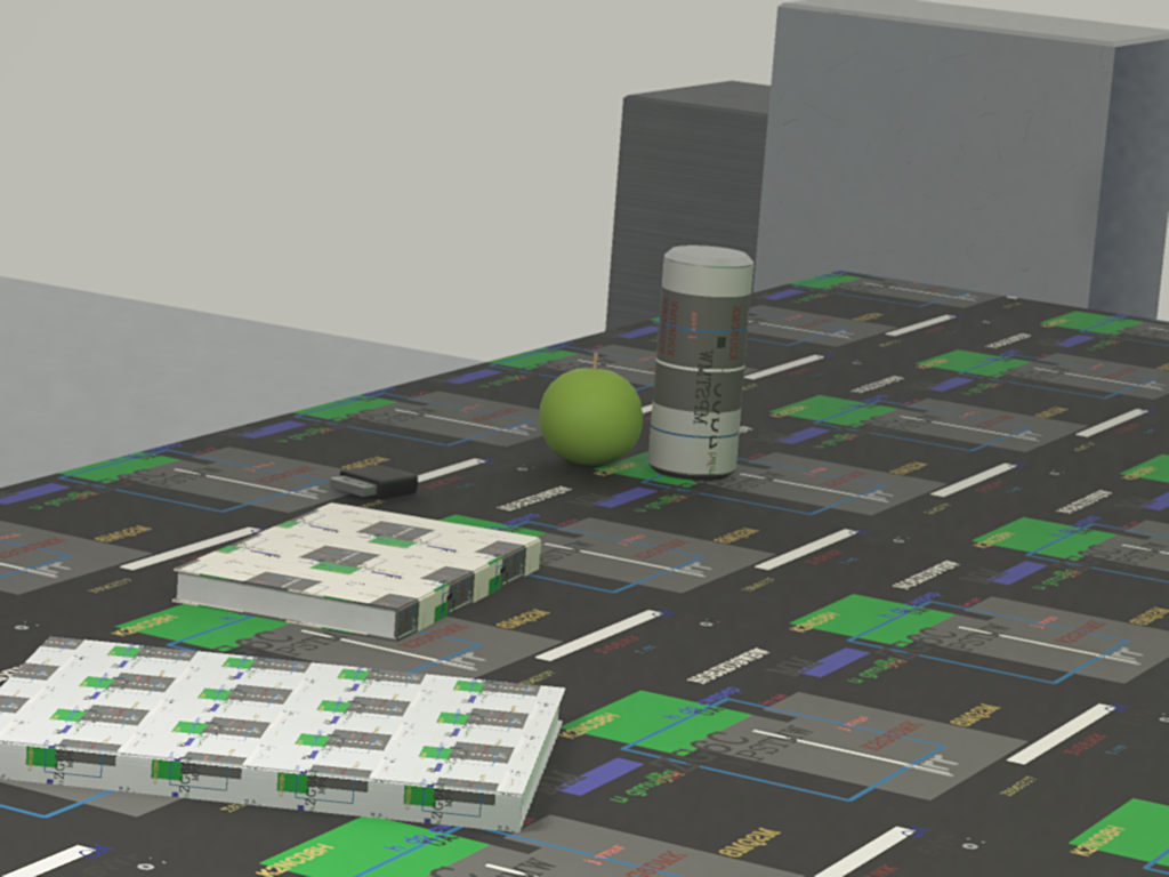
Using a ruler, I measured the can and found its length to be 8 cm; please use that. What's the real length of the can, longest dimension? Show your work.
Actual size = 8.0 cm (your figure)
So the length is 8.0 cm.
